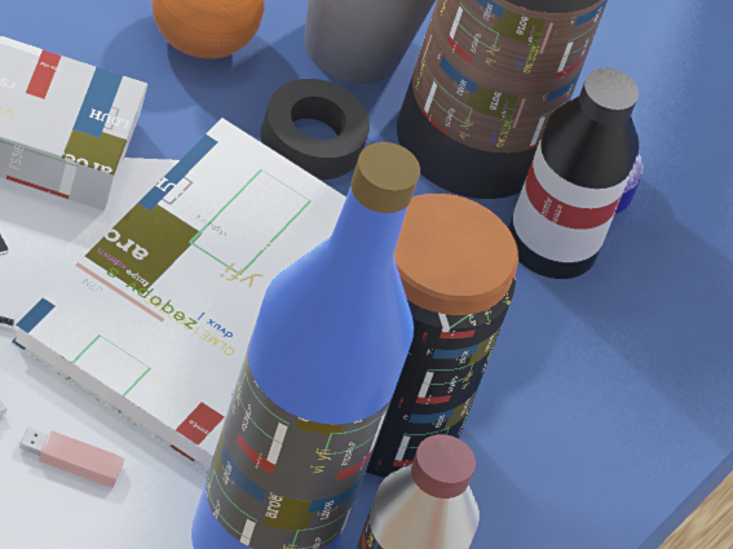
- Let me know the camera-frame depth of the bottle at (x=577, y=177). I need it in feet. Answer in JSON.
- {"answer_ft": 8.4}
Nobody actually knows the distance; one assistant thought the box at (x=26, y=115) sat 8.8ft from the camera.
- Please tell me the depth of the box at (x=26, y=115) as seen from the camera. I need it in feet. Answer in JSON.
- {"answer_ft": 8.4}
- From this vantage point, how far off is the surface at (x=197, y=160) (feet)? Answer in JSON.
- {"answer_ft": 8.5}
